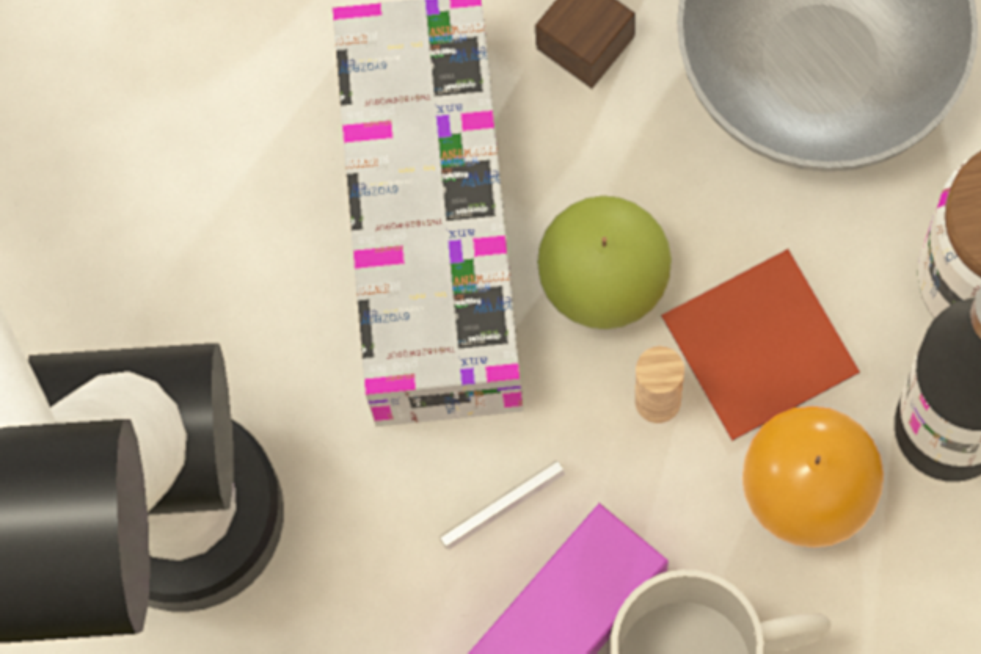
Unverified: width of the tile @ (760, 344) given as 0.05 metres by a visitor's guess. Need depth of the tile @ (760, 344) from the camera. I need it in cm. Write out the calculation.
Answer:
Real span ≈ 7.5 cm
Opposite edges: (697, 378), (823, 308)
Apparent span = sqrt((823 - 697)^2 + (378 - 308)^2) = 144 px
Focal length ≈ 3020 px
Distance = focal length * real span / apparent span = 3020 * 7.5 / 144 = 157.3 cm
